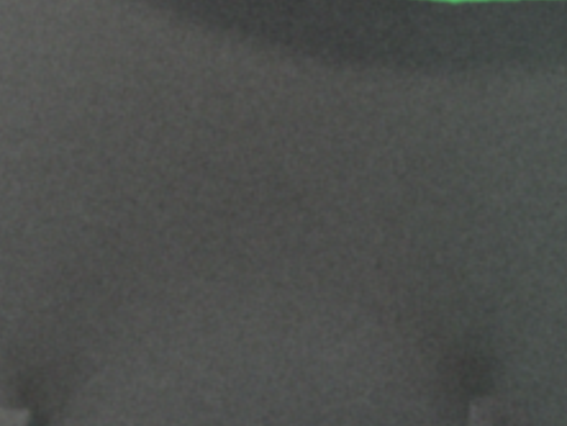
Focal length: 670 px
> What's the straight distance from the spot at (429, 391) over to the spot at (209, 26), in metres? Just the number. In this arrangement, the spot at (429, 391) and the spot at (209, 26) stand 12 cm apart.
0.12
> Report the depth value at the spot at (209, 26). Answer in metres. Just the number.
0.14
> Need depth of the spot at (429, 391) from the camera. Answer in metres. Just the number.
0.19
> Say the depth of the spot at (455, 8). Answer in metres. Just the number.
0.141
